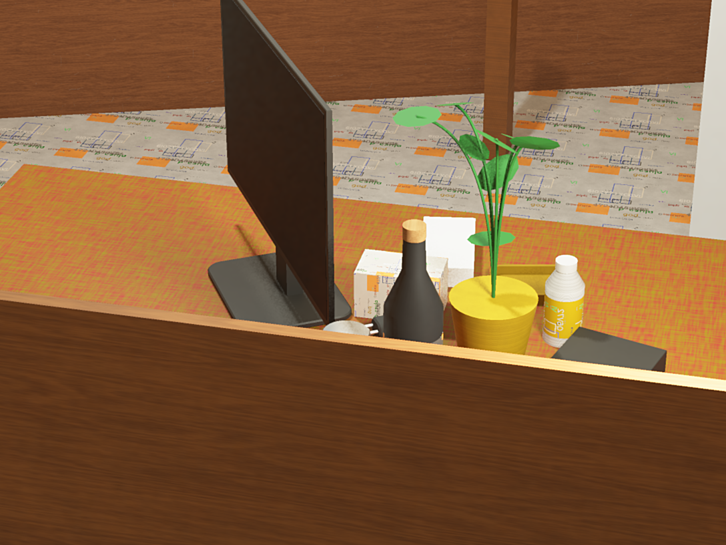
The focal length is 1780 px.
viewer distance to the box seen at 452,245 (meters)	2.7
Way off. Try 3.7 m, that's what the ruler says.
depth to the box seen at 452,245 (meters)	3.7
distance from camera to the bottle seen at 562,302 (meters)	3.4
